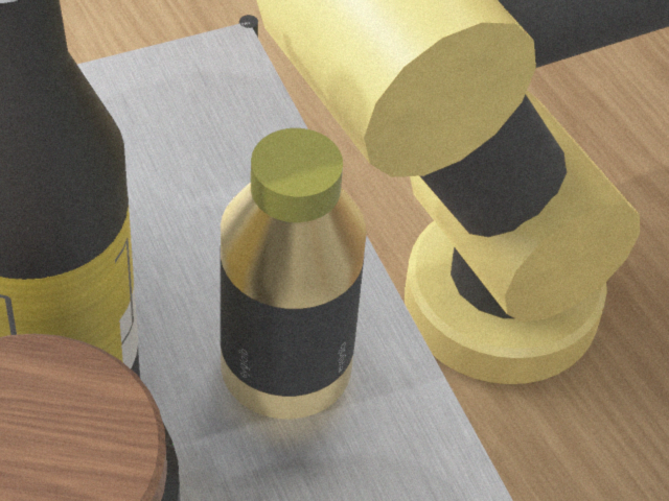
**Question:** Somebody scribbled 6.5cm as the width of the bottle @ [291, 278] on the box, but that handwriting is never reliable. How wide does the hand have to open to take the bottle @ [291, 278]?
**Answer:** Close to 4.8cm.

